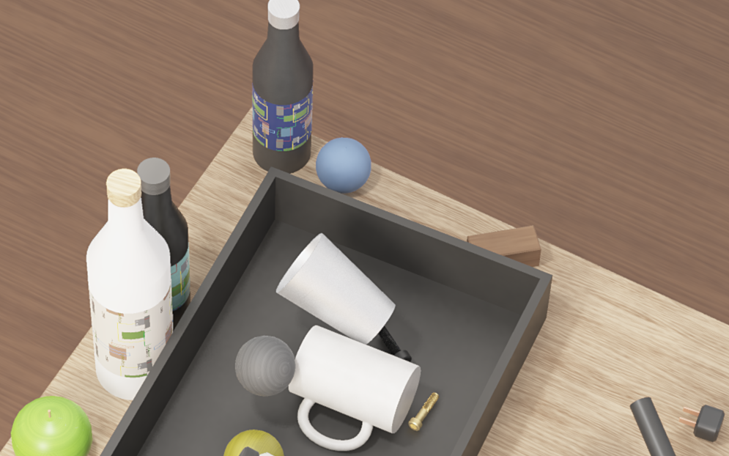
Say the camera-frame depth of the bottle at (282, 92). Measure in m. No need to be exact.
2.8 meters

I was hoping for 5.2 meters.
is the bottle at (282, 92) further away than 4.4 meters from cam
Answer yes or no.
No

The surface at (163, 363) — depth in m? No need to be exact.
2.7 meters

